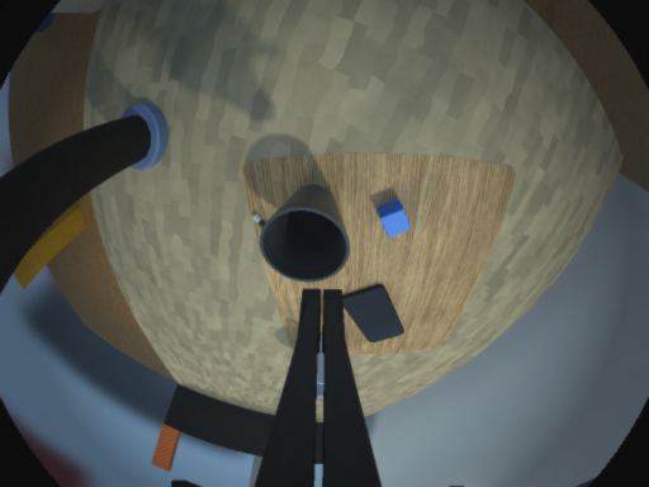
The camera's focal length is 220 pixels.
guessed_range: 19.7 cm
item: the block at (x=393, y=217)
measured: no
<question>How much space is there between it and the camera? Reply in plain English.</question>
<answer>The distance between the lens and the block at (x=393, y=217) is 22.7 cm.</answer>
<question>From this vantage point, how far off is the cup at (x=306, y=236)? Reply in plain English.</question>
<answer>The cup at (x=306, y=236) has a depth from the camera of 25.1 cm.</answer>
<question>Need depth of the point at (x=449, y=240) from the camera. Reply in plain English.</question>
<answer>The distance between the lens and the point at (x=449, y=240) is 27 cm.</answer>
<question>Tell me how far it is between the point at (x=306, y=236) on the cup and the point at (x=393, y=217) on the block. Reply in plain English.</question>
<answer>The segment joining the point at (x=306, y=236) on the cup and the point at (x=393, y=217) on the block has a length of 9.9 cm.</answer>
